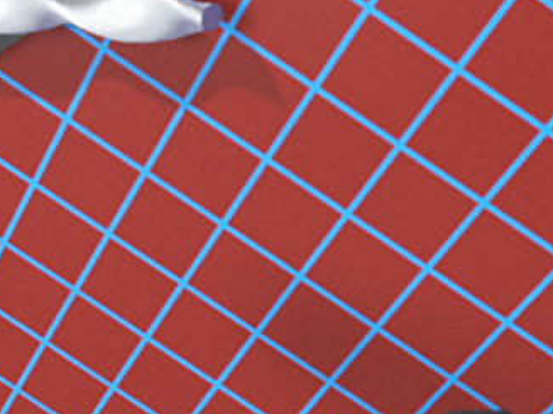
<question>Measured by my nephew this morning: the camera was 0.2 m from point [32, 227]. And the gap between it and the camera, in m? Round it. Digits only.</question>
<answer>0.2</answer>
